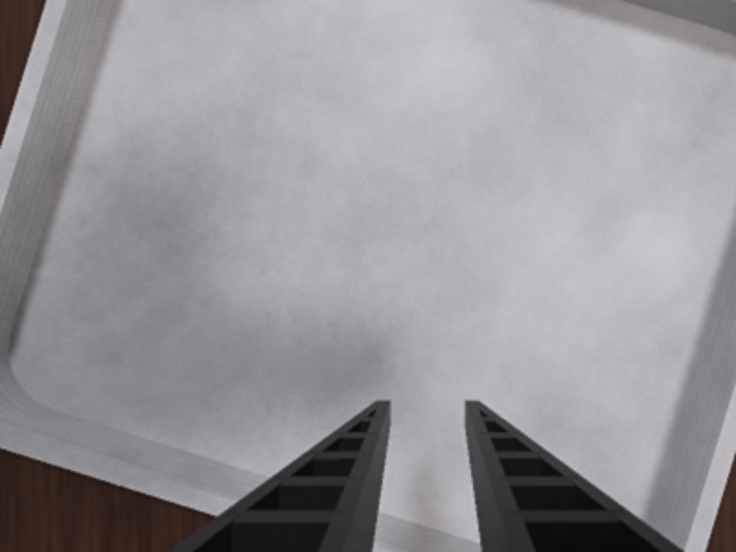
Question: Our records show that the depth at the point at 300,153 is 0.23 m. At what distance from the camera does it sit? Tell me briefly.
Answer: The point at 300,153 sits 0.23 m from the camera.

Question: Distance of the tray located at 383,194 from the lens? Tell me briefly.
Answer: The camera is separated from the tray located at 383,194 by 0.226 m.

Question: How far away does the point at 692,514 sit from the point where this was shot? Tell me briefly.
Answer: In camera coordinates, the point at 692,514 has a depth of 0.196 m.

